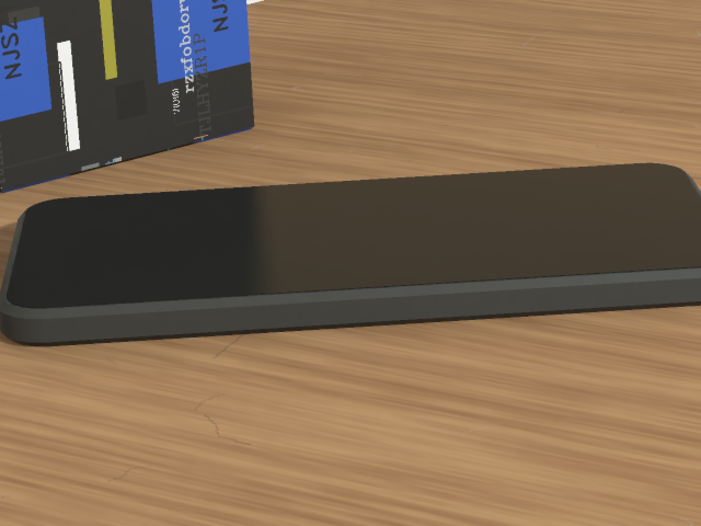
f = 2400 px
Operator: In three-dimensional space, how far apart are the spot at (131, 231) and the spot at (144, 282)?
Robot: roughly 0.032 meters
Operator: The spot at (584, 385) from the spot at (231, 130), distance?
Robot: roughly 0.186 meters
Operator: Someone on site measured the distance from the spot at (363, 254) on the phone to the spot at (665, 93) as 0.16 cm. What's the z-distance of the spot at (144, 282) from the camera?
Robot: roughly 0.487 meters
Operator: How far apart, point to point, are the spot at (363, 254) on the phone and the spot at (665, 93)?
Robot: It looks closer to 0.158 meters, so I'd double-check that 0.16 cm.
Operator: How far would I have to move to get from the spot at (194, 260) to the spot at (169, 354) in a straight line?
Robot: roughly 0.032 meters
